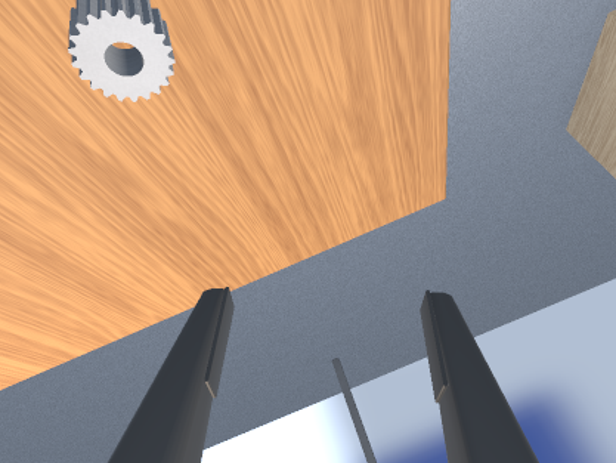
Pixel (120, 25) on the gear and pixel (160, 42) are 1.1 centimeters apart.
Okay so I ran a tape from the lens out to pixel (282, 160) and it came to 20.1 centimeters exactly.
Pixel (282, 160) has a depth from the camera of 20.1 centimeters.
